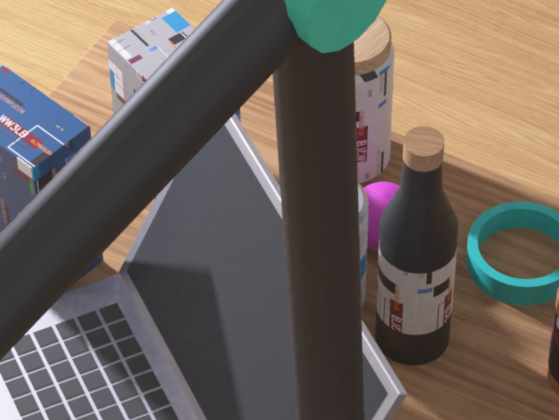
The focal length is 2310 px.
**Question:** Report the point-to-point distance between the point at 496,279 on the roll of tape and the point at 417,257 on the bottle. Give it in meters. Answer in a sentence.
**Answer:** I'd say 0.15 metres.

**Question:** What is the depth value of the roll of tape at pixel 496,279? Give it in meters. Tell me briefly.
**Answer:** 1.88 metres.

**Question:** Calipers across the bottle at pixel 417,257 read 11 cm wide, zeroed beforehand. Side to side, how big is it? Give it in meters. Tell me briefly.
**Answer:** 0.11 metres, going by the figure you gave.

